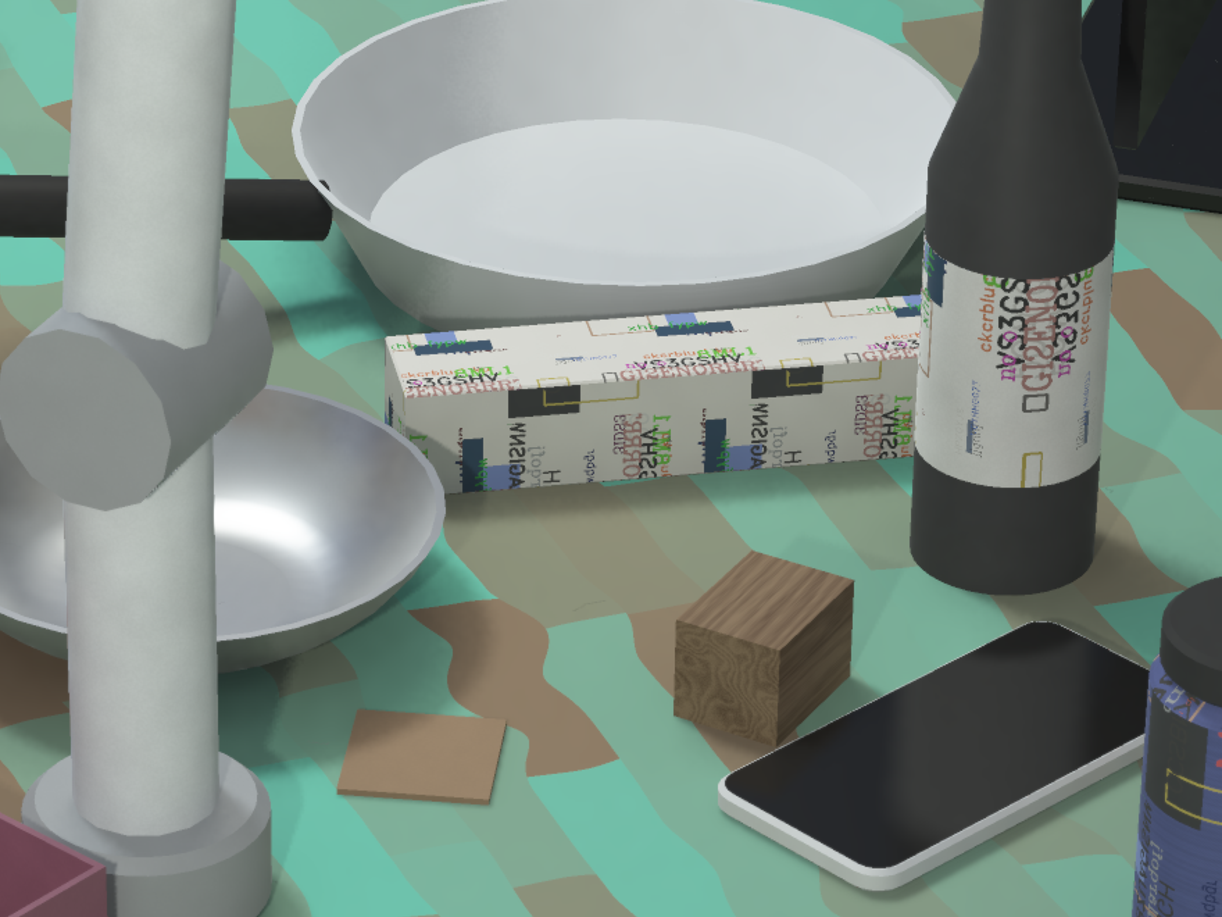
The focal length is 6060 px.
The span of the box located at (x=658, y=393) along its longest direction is 0.18 m.
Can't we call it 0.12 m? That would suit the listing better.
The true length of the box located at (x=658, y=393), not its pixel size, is 0.18 m.
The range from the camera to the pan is 2.22 m.
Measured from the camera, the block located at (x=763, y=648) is 1.87 m away.
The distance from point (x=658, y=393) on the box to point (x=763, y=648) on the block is 0.17 m.
